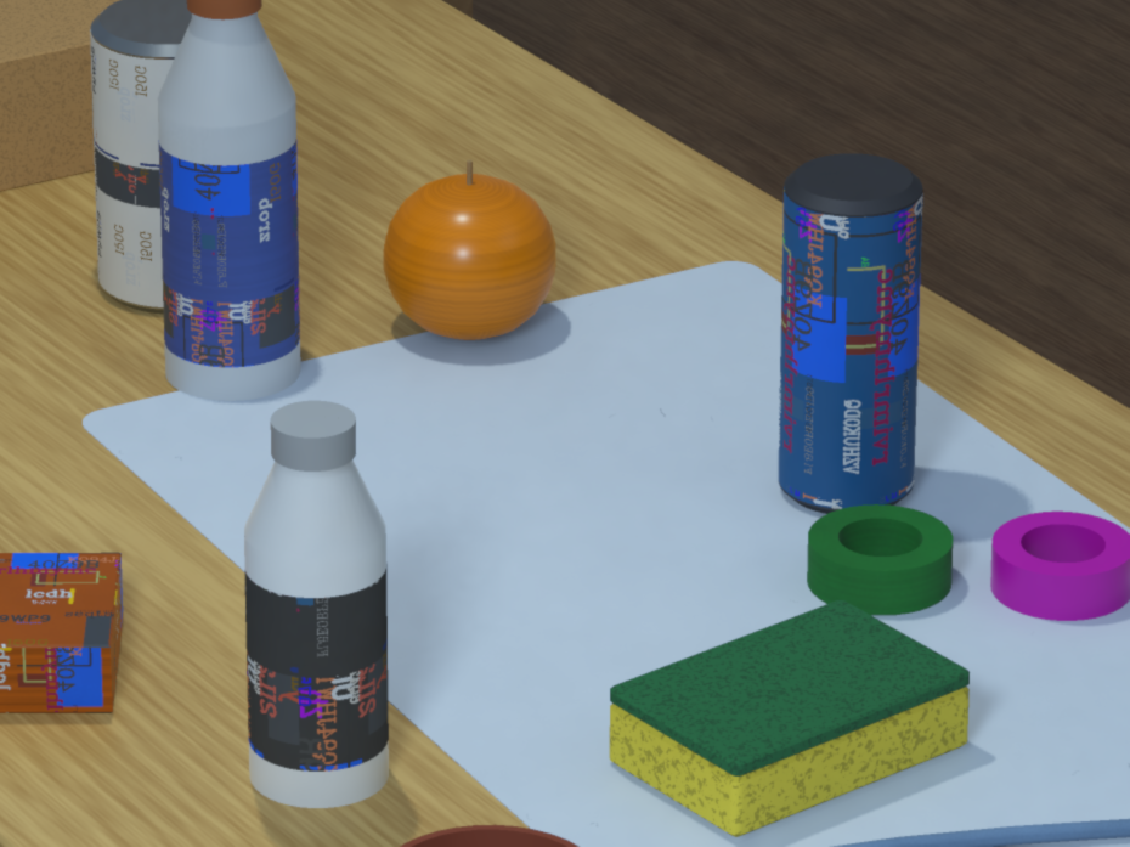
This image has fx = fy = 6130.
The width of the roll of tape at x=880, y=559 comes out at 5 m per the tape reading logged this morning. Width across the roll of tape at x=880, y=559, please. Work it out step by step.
5 m can't be right, so I'll go by the picture.
Distance from the camera ≈ 231.2 cm
Endpoints: (808, 557), (951, 562)
Size in pixels = √((951 − 808)² + (562 − 557)²) = 143 px
Physical size = distance from the camera × size in pixels ÷ focal length = 231.2 × 143 ÷ 6130 = 5.4 cm
